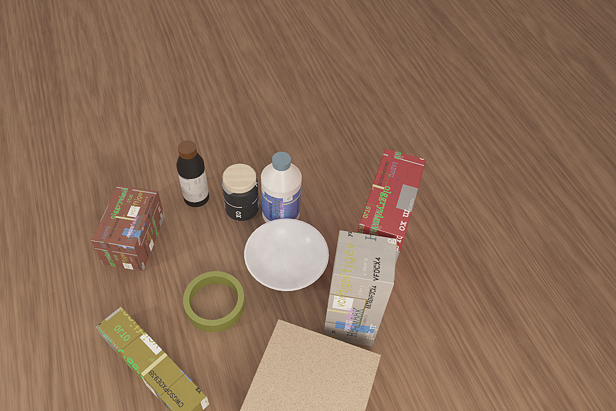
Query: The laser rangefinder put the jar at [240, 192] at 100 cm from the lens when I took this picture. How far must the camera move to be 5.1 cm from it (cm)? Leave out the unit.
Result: 94.9
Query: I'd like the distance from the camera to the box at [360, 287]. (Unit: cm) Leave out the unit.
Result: 78.1
